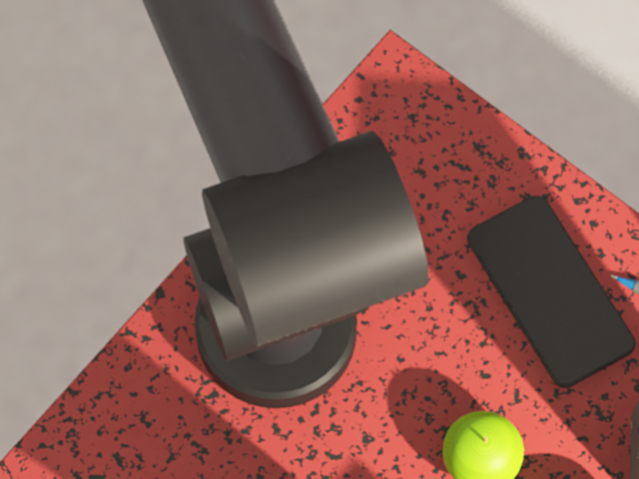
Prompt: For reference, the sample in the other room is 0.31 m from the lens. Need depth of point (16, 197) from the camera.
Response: About 2.8 m.

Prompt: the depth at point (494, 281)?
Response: About 1.8 m.

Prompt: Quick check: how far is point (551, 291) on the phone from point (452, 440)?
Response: About 0.16 m.

